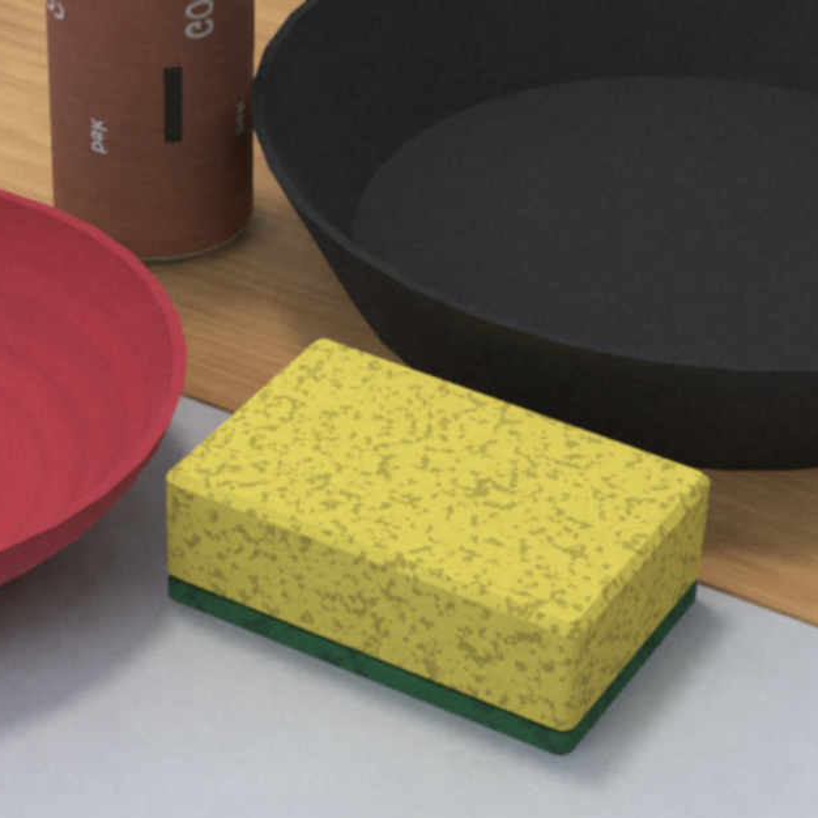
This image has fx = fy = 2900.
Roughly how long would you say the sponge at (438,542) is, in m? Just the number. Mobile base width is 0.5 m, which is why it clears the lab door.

0.111

